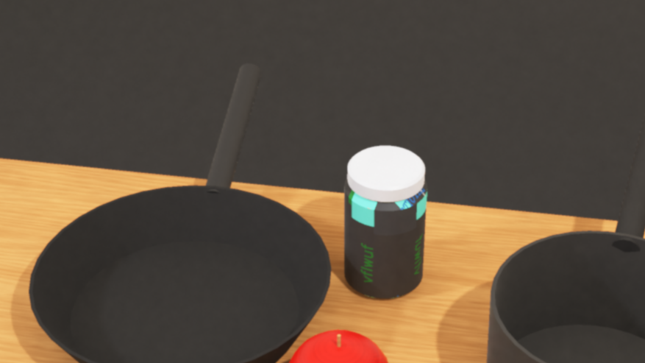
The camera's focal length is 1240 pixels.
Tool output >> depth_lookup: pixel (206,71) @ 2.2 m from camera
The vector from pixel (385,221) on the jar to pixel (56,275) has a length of 0.2 m.
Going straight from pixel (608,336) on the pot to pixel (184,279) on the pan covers 0.26 m.
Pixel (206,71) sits 2.2 m from the camera.
